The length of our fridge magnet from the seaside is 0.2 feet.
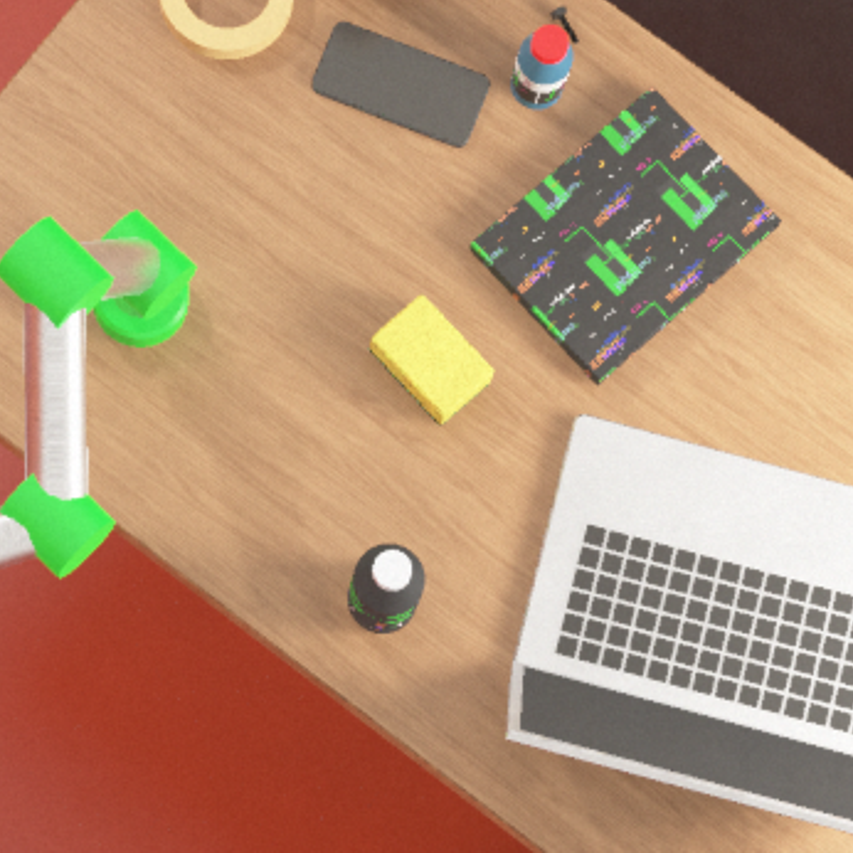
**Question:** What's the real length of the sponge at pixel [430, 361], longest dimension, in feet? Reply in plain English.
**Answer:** The longest visible dimension of the sponge at pixel [430, 361] is 0.3 feet.

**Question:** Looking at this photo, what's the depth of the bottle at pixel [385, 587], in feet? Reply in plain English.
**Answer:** The distance between the lens and the bottle at pixel [385, 587] is 10.4 feet.

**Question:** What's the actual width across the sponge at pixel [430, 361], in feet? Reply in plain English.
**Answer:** Measured across, the sponge at pixel [430, 361] comes to 0.2 feet.

